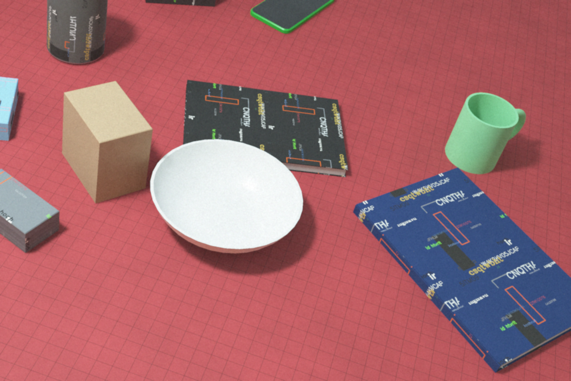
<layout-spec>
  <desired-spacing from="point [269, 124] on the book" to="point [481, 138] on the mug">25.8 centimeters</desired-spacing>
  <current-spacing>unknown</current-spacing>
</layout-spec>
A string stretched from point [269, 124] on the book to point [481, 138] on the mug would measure 26.7 centimeters.
